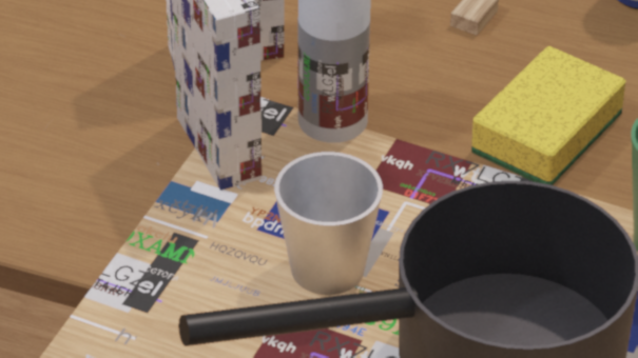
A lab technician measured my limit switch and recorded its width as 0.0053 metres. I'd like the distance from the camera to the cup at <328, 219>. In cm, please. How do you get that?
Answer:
Physical size ≈ 7.1 cm
Endpoints: (279, 212), (372, 233)
Size in the image = √((372 − 279)² + (233 − 212)²) = 95 px
Focal length ≈ 2500 px
Depth = focal length × physical size ÷ size in the image = 2500 × 7.1 ÷ 95 = 186.8 cm
